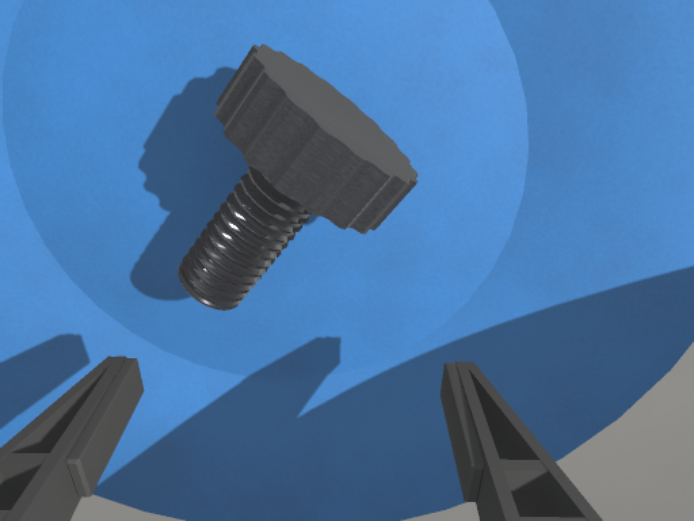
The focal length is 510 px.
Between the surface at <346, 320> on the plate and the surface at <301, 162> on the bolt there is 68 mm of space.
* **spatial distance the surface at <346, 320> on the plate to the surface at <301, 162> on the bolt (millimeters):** 68
